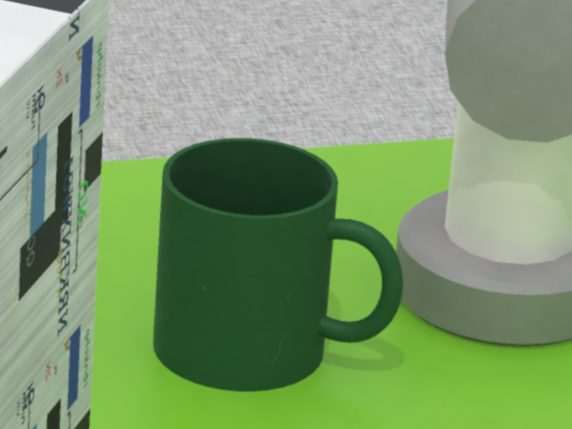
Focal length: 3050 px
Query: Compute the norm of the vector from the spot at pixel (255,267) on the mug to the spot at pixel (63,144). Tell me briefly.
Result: roughly 27.5 centimeters
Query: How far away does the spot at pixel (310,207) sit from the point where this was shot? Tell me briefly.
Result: Its depth is about 138 centimeters.
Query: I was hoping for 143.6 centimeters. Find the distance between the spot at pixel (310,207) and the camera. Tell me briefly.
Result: It's about 138 centimeters away.
